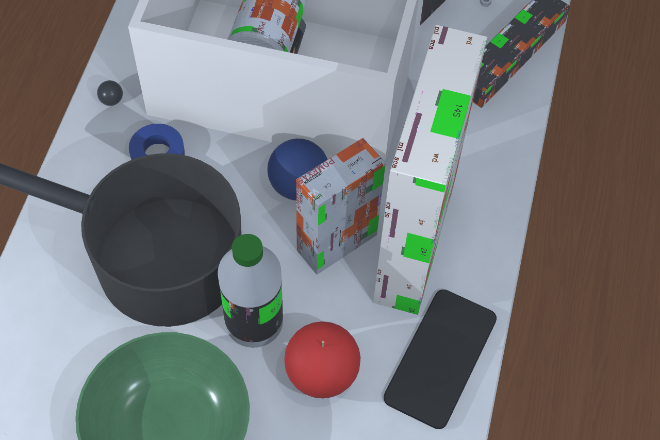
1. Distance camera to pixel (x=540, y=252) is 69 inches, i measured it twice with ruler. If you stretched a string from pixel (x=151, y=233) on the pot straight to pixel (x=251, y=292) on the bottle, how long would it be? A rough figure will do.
7 inches
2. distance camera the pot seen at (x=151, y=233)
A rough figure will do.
42 inches
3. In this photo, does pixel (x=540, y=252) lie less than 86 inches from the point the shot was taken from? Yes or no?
yes
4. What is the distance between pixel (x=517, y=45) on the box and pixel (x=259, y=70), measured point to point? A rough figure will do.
11 inches
